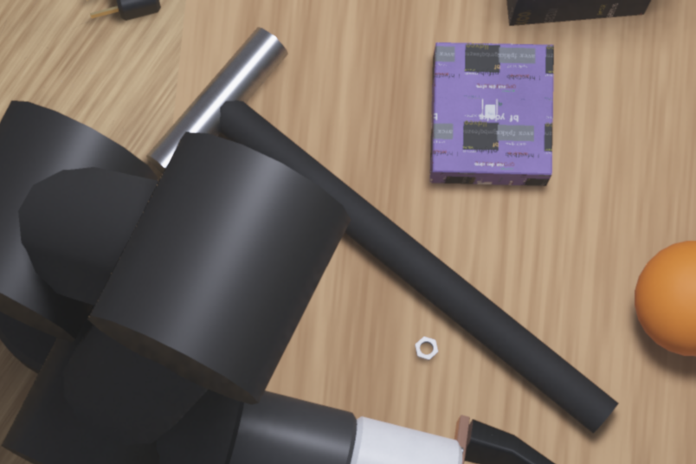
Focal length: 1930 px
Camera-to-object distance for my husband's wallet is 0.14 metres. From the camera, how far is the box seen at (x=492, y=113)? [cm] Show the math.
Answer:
Physical span ≈ 7.6 cm
Edge pixels: (431, 112), (552, 115)
Apparent span = sqrt((552 - 431)^2 + (115 - 112)^2) = 121 px
Depth = focal length * physical span / apparent span = 1930 * 7.6 / 121 = 121.2 cm
